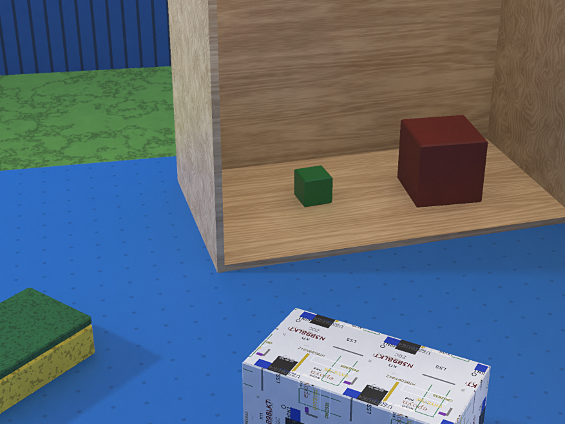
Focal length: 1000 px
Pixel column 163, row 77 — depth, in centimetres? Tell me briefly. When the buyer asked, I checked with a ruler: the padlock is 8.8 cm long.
Roughly 356.9 cm.
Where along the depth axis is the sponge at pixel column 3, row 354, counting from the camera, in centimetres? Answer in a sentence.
It's about 65.1 cm away.
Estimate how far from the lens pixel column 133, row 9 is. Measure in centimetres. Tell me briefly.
Roughly 355.5 cm from the viewpoint.
